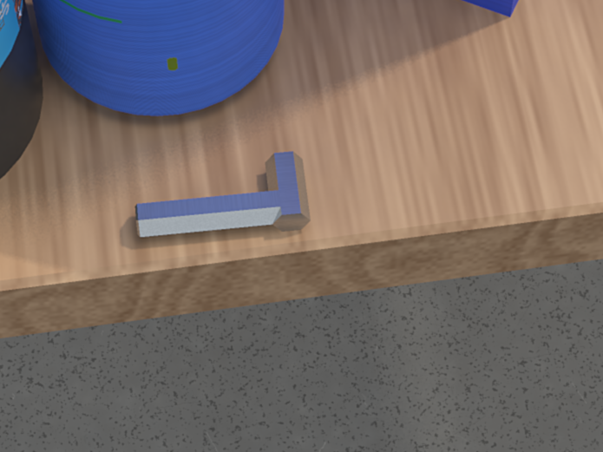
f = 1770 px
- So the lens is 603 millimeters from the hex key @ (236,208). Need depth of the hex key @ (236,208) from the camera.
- 603 millimeters
